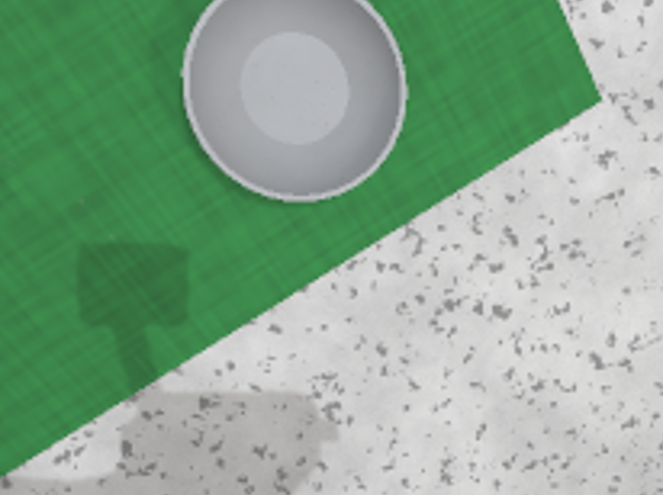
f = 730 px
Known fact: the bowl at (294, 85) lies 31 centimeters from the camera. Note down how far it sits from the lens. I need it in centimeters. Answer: The camera sees the bowl at (294, 85) at a depth of 31 centimeters.
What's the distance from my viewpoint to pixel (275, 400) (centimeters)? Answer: Relative to the camera, pixel (275, 400) sits at a depth of 34 centimeters.
